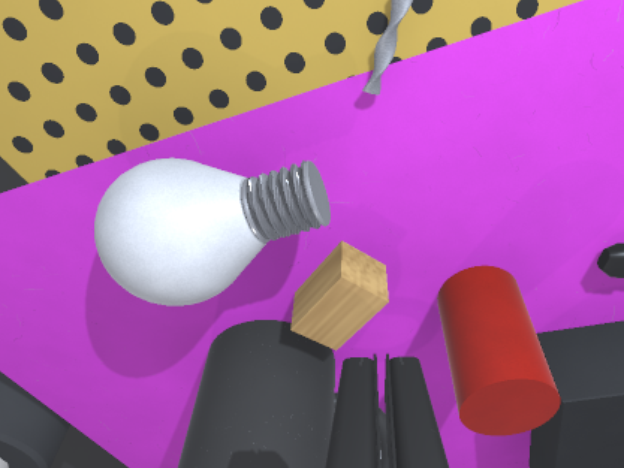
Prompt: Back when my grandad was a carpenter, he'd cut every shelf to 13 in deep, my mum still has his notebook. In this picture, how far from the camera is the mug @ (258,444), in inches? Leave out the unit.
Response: 8.4

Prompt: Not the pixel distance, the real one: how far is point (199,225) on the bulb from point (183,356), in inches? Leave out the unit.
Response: 5.7

